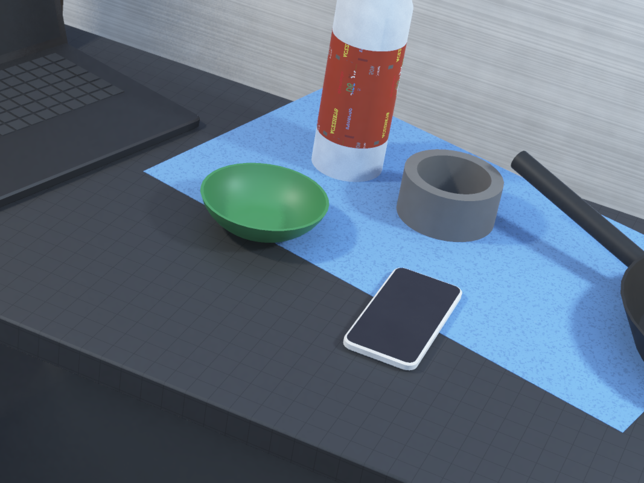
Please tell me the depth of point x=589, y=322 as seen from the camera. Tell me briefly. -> 1.34 m, roughly.
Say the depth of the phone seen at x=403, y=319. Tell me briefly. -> 1.29 m.
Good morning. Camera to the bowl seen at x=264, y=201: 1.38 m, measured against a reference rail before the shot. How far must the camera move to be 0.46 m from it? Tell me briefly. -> It works out to 0.92 m.
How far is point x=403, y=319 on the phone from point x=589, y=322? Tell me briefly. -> 0.18 m
